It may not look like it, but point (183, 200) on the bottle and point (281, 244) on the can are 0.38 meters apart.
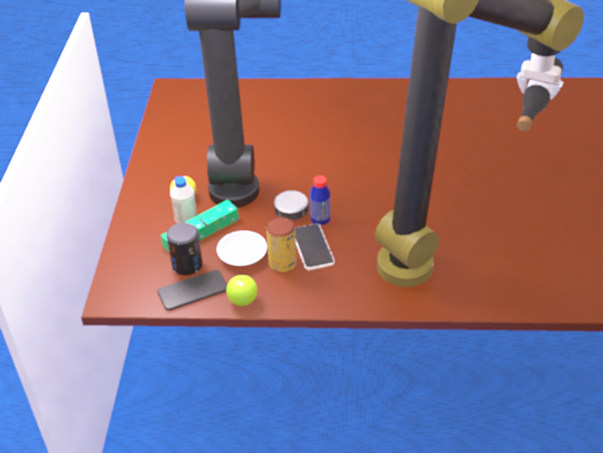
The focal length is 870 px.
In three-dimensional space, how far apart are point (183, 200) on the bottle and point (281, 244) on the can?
The stated value is 0.38 meters.
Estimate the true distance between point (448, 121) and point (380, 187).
I get 0.45 meters.
